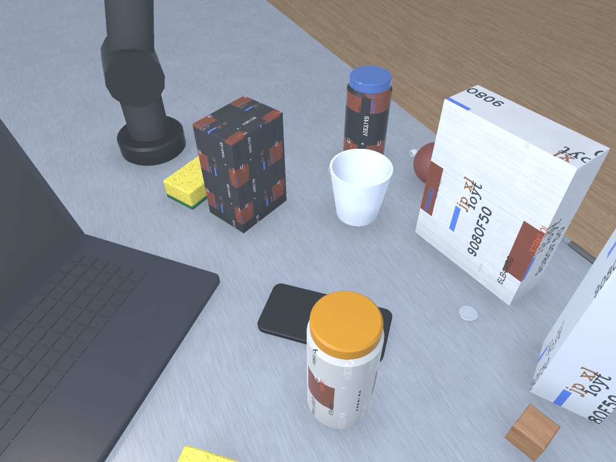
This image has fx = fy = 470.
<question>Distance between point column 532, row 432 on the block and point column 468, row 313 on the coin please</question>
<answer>6.2 inches</answer>
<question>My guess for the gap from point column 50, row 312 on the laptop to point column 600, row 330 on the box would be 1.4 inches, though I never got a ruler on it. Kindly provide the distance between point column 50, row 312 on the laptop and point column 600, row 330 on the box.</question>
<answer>22.8 inches</answer>
